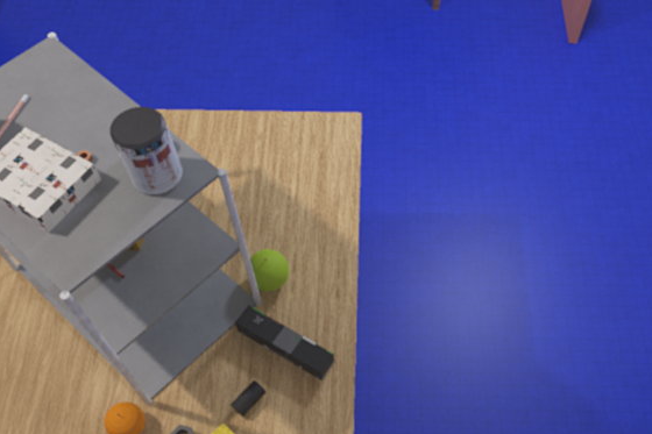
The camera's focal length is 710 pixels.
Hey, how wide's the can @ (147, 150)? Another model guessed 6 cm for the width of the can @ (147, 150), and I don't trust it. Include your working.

Distance ≈ 96.4 cm
Opposite edges: (122, 162), (170, 139)
Apparent span = √((170 - 122)² + (162 - 139)²) = 53 px
Real span = distance × apparent span / focal length = 96.4 × 53 / 710 = 7.2 cm
